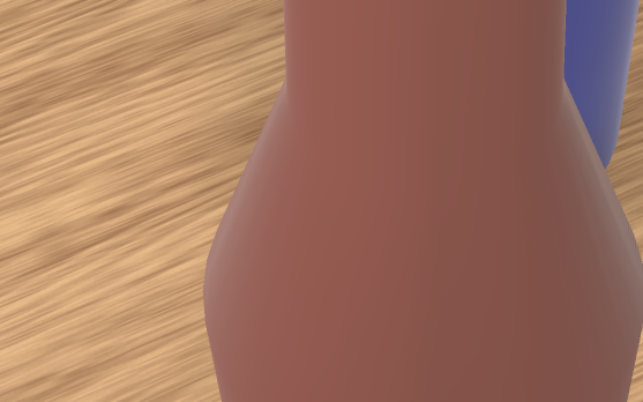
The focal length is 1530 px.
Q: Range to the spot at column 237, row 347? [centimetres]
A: It's 19.6cm away.
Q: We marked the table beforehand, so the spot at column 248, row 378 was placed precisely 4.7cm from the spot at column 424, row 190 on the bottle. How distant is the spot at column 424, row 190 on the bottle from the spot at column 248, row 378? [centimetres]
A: 4.7cm, as you mentioned.
